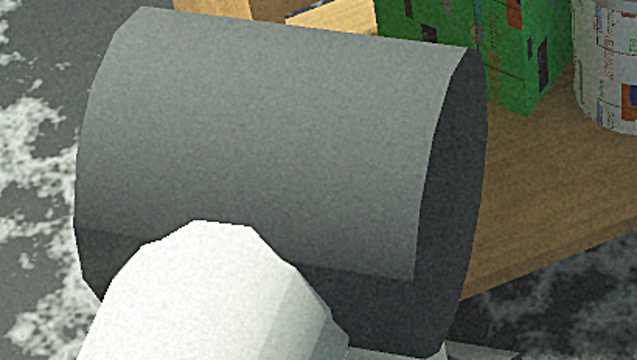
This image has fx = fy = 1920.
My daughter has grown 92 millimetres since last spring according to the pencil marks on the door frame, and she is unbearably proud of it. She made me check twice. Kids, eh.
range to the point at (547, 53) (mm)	1073
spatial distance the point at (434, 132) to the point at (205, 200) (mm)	77
